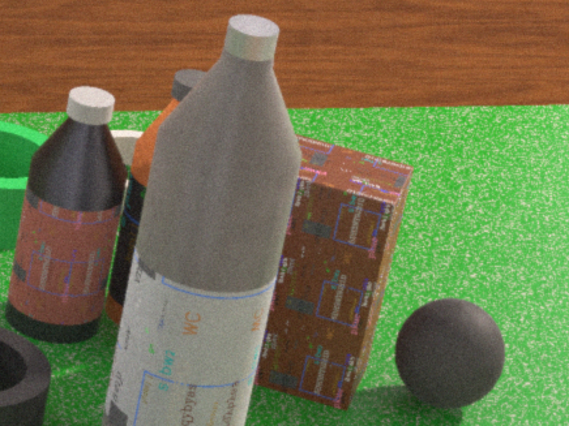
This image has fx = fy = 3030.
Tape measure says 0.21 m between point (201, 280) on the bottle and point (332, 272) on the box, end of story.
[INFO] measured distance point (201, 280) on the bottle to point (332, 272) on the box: 0.21 m
